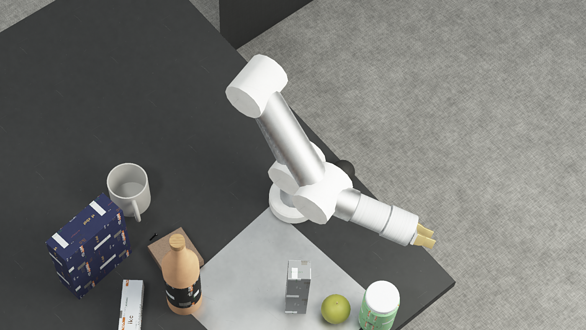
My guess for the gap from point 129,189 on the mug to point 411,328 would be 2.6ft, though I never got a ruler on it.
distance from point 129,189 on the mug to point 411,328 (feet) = 3.3
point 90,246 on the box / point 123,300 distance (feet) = 0.5
